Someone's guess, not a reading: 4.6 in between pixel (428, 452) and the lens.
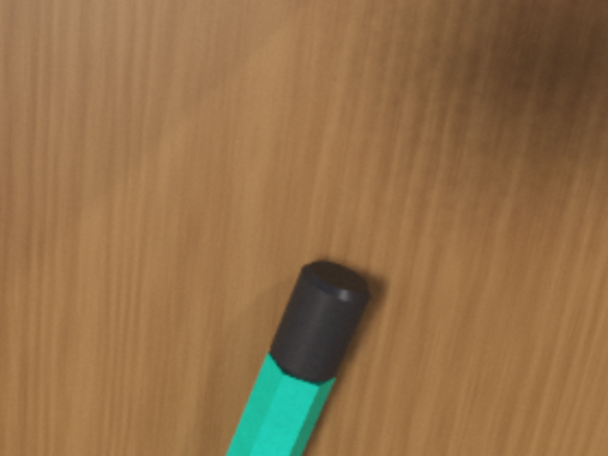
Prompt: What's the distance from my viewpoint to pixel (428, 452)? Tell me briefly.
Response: It's about 5 in away.

